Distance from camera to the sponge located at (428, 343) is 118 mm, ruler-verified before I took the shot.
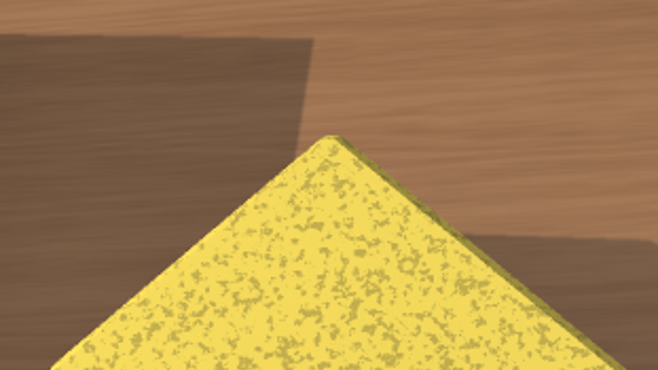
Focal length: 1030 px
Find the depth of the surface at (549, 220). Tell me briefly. Depth: 156 mm.
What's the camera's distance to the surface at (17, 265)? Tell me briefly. 164 mm from the camera.
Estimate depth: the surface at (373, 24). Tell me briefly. Depth: 180 mm.
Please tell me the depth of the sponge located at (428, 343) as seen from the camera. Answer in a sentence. The camera is 118 mm from the sponge located at (428, 343).
